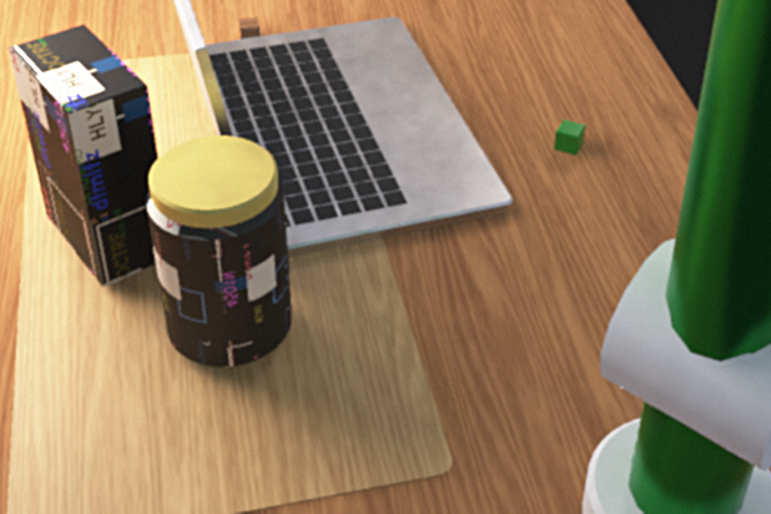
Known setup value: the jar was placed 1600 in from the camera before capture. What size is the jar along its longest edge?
6.1 in
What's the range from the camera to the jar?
That 1600 in doesn't fit this picture. I'd estimate 28.2 in.
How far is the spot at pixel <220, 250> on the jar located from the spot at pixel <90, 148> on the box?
5.2 in
